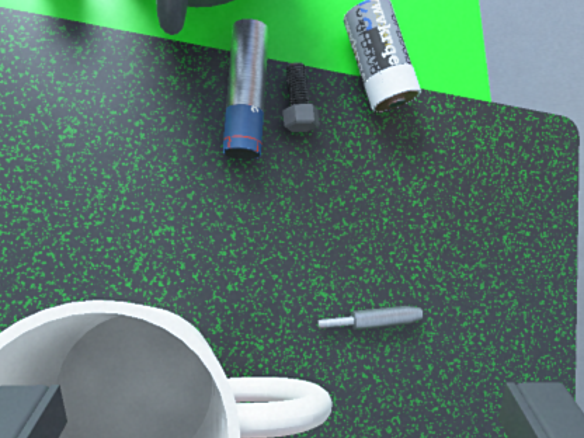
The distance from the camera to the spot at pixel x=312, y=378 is 0.253m.
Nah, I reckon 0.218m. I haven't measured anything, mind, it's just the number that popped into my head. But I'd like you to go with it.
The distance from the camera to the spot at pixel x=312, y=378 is 0.253m.
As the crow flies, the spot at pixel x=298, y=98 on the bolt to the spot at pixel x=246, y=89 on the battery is 0.027m.
